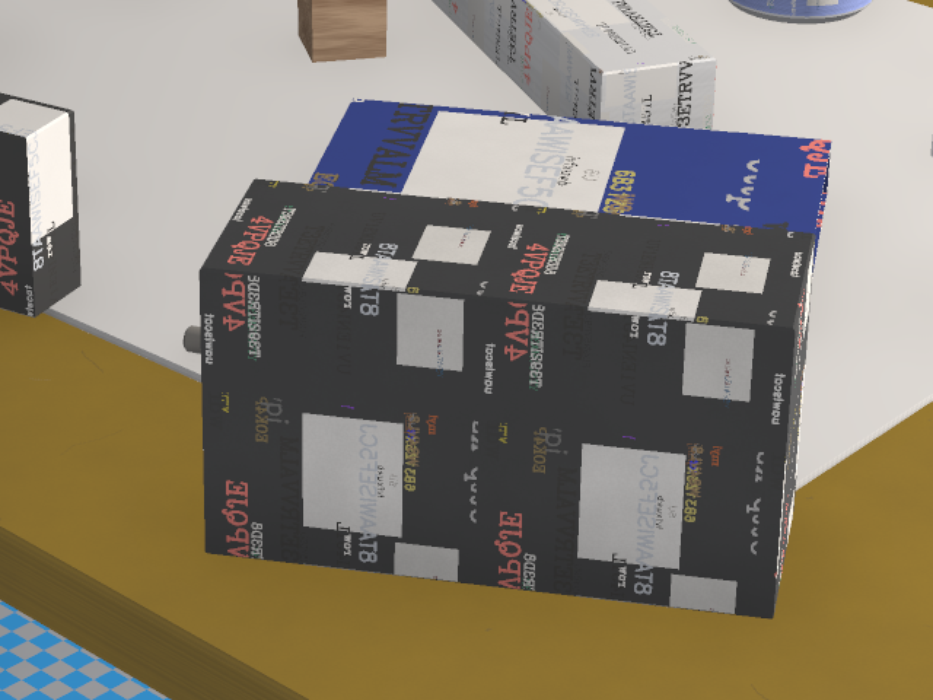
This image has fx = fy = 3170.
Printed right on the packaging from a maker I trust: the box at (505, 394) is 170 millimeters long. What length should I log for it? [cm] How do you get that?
Actual size = 17.0 cm (given)
So the length is 17.0 cm.
